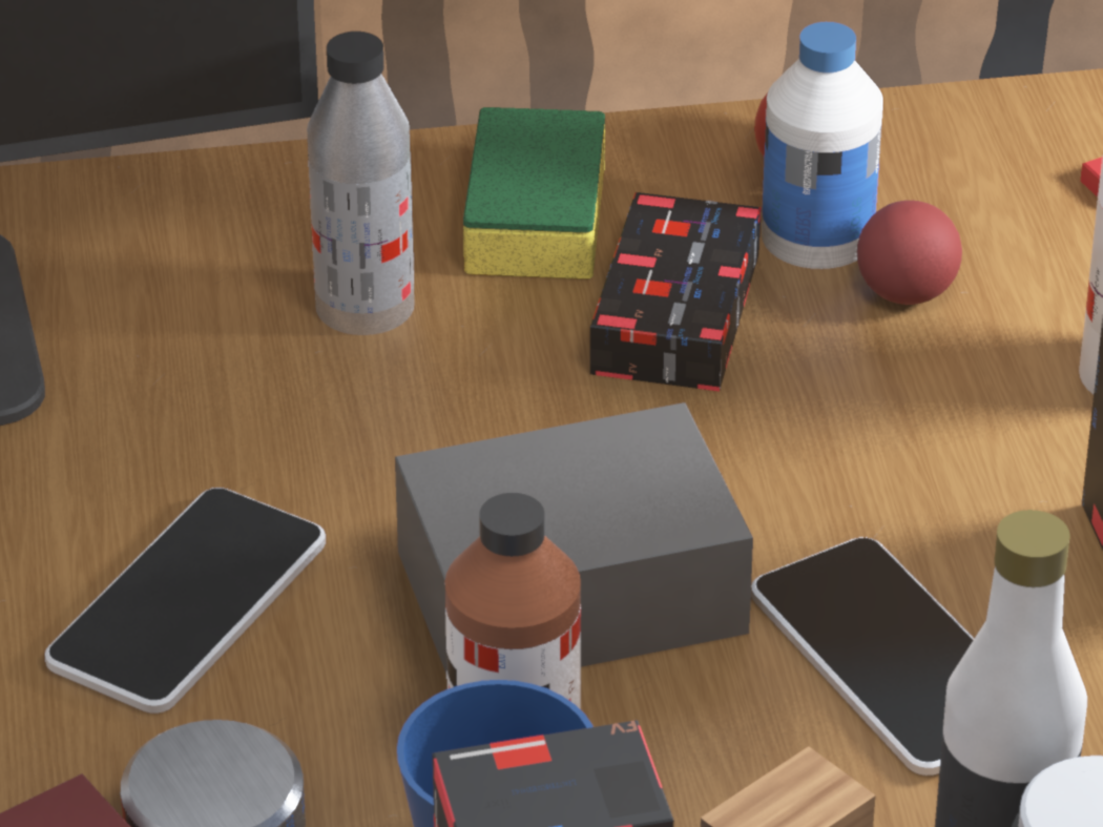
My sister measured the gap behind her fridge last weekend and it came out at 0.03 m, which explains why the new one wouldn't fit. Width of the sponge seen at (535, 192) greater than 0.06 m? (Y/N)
Y
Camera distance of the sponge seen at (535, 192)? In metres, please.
2.13 m
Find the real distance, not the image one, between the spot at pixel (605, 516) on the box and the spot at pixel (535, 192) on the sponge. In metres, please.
0.31 m
